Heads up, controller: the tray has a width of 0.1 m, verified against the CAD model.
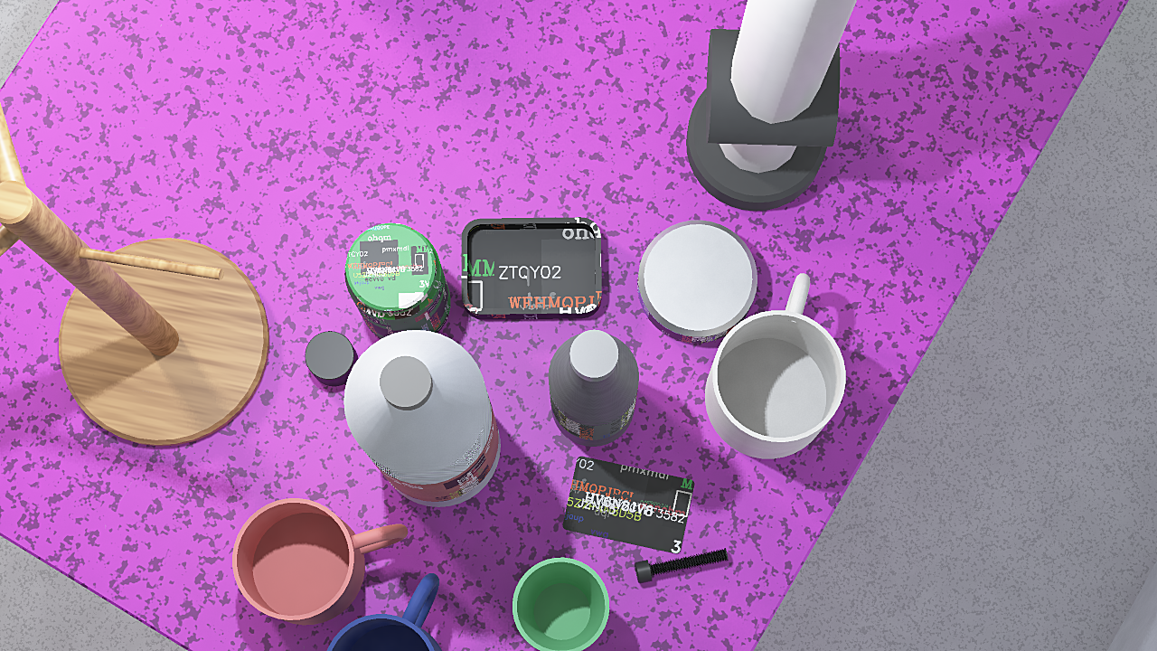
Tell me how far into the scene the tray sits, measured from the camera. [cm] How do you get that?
Real size = 10.0 cm (as stated)
Edges: (461, 269), (600, 267)
Size in the image = sqrt((600 - 461)**2 + (269 - 267)**2) = 139 px
Focal length ~ 2260 px
Distance = focal length * real size / size in the image = 2260 * 10.0 / 139 = 162.6 cm
